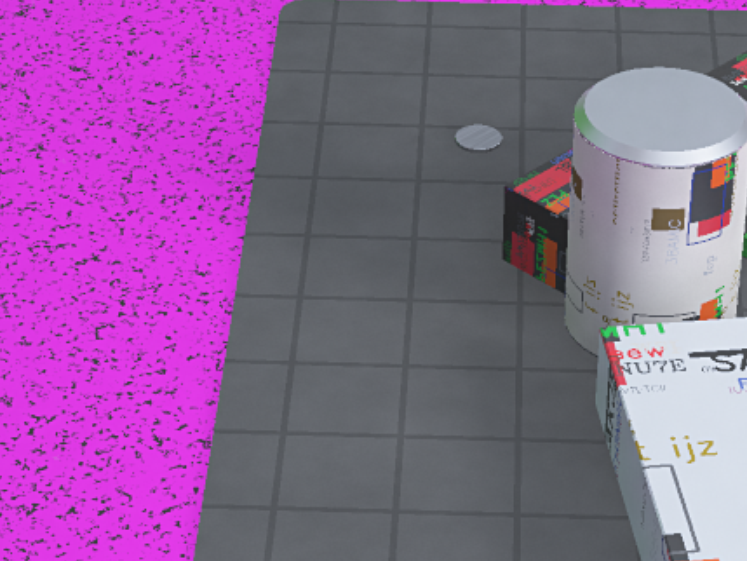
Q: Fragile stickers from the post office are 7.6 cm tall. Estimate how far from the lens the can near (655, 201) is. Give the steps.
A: Physical size ≈ 10.6 cm
Edges: (653, 322), (666, 68)
Size in pixels = √((666 − 653)² + (322 − 68)²) = 254 px
Focal length ≈ 2690 px
Distance from the camera = focal length × physical size / size in pixels = 2690 × 10.6 / 254 = 112.3 cm
